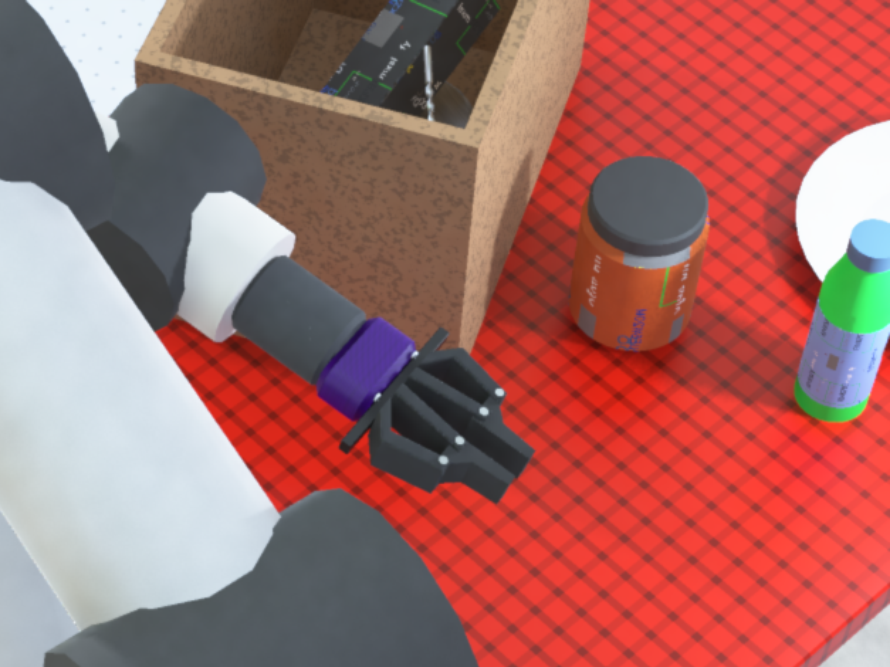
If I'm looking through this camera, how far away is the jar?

1.46 metres

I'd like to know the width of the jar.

0.07 metres

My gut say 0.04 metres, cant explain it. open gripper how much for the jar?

0.07 metres

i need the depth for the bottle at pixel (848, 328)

1.43 metres

